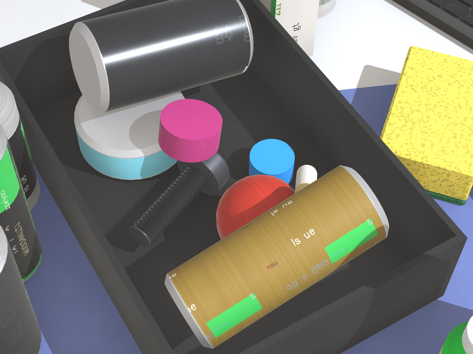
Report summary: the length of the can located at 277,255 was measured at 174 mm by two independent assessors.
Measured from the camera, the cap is 802 mm away.
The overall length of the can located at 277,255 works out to 174 mm.
